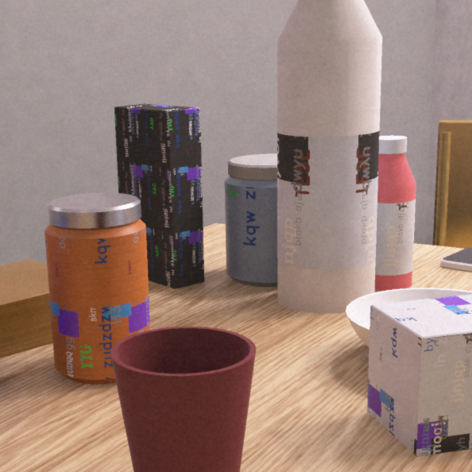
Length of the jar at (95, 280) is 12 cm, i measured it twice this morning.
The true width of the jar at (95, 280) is 6 cm.
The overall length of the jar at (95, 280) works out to 12 cm.
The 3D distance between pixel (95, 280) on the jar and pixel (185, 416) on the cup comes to 18 cm.
